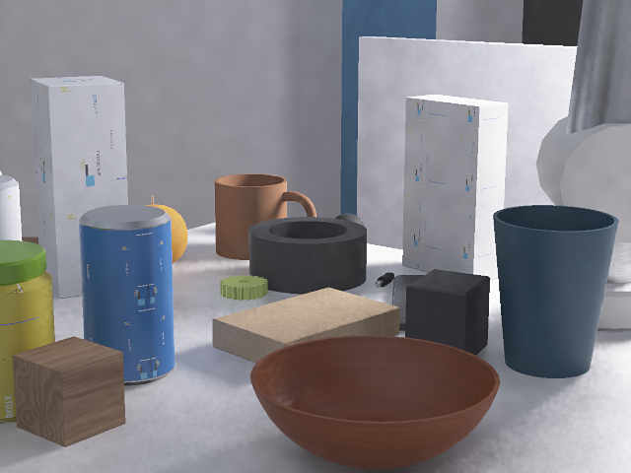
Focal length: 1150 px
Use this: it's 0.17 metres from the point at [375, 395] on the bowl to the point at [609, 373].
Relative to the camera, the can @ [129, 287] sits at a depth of 0.697 metres.
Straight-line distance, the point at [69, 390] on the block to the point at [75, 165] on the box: 0.298 metres.
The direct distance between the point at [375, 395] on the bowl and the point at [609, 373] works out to 0.17 metres.
